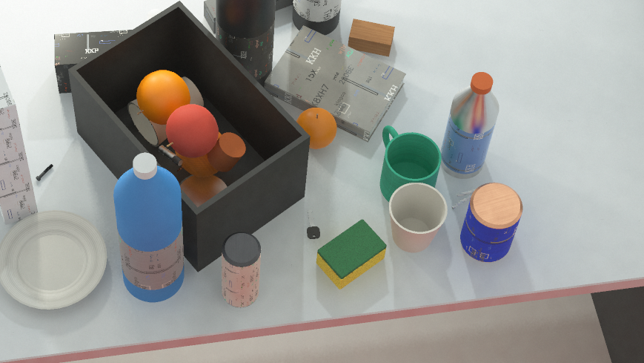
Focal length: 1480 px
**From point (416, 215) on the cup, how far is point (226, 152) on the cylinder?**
roughly 0.31 meters

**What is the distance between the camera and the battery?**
2.14 meters or so.

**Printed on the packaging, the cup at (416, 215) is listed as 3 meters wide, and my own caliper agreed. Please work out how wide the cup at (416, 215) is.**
About 0.08 meters, going by the photo. Is 3 meters a typo?

